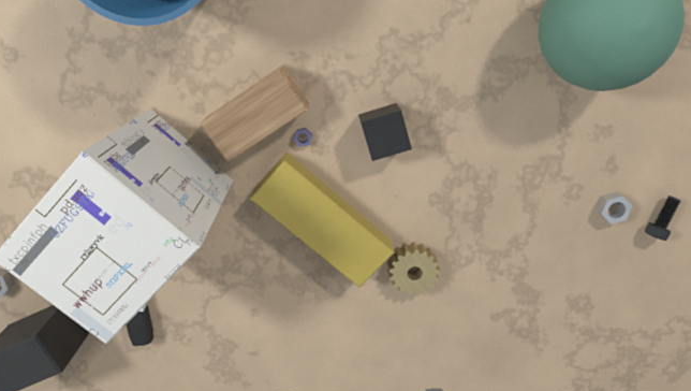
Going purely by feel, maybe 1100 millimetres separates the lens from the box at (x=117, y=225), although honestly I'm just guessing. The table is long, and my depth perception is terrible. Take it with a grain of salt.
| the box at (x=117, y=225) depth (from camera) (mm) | 243 |
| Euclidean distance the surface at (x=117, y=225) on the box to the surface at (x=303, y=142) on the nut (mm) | 124 |
